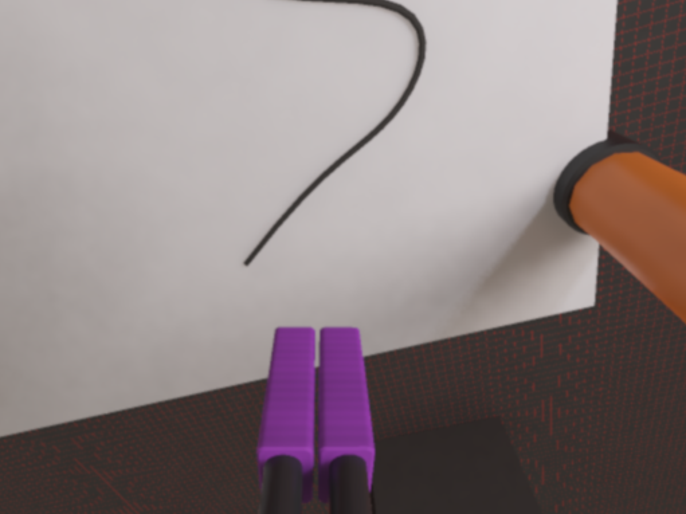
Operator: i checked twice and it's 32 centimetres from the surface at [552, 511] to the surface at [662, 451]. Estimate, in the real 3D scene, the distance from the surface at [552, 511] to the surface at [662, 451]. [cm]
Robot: The answer is 32 centimetres.
